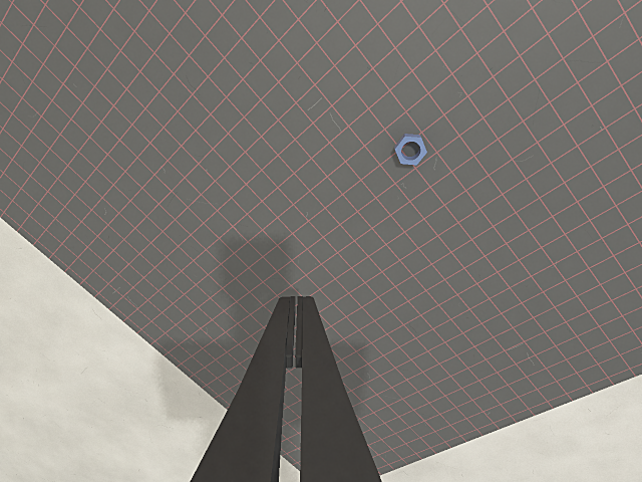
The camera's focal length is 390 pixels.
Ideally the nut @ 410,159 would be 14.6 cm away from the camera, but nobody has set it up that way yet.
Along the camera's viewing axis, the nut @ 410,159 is 18.4 cm out.
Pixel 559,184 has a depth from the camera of 18.3 cm.
